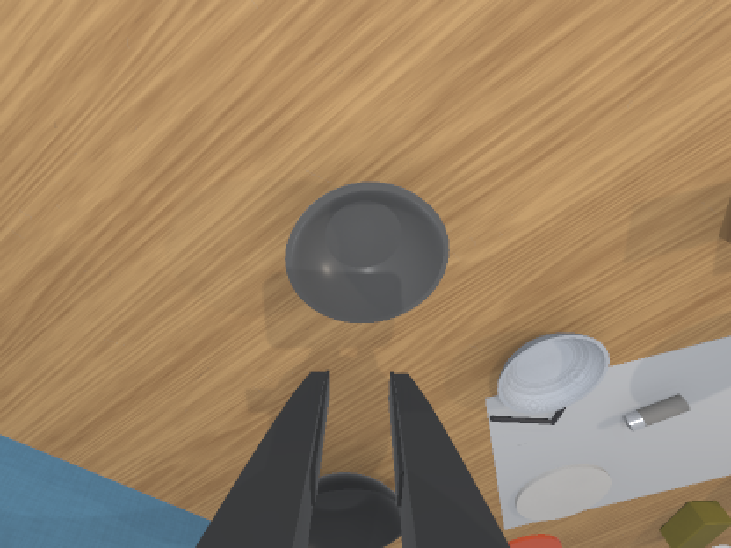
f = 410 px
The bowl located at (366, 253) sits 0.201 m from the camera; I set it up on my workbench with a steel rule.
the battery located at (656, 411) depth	0.297 m
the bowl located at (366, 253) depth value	0.201 m
